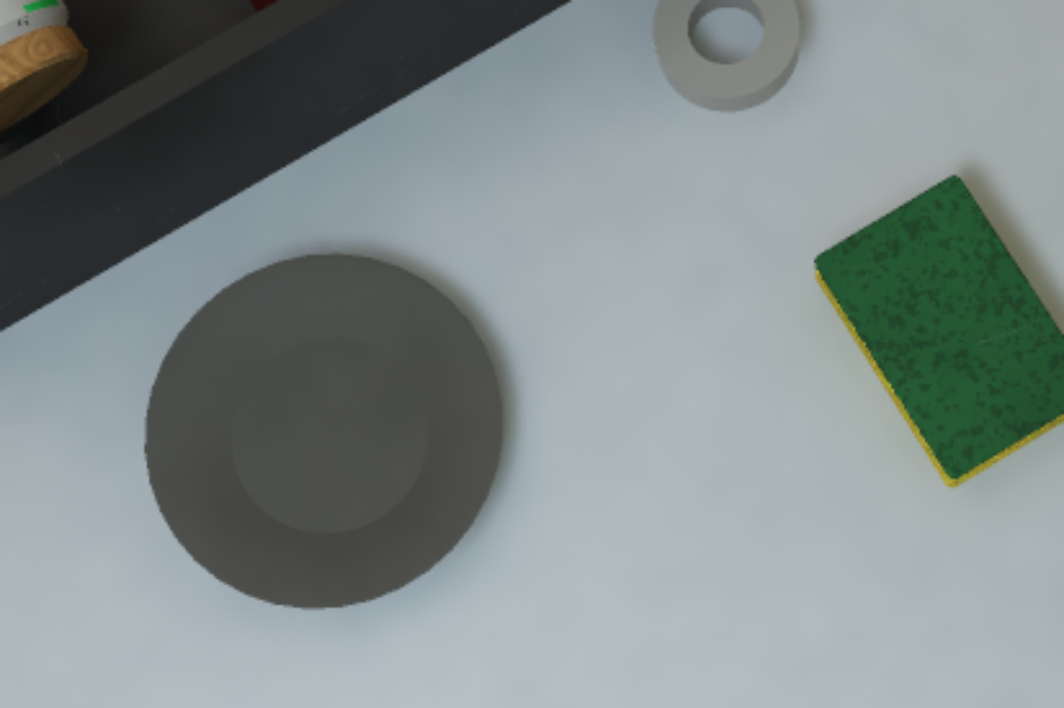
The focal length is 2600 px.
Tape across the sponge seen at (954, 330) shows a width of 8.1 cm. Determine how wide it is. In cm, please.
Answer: I'll go with the given 8.1 cm.
